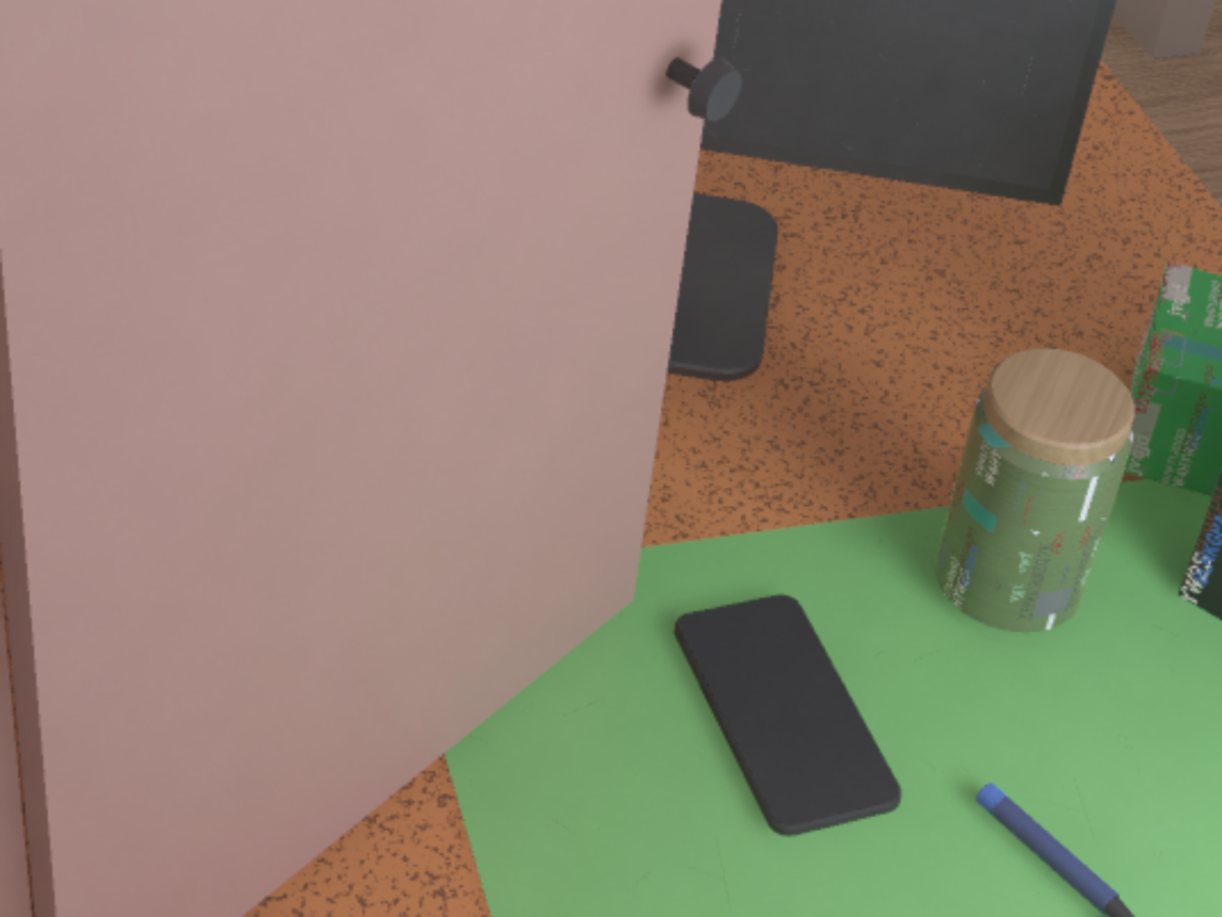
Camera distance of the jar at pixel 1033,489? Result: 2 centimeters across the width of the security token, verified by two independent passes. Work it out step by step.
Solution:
Physical size ≈ 8.0 cm
Edge pixels: (960, 466), (1108, 513)
Size in pixels = √((1108 − 960)² + (513 − 466)²) = 155 px
Focal length ≈ 2490 px
Distance = focal length × physical size / size in pixels = 2490 × 8.0 / 155 = 128.5 cm
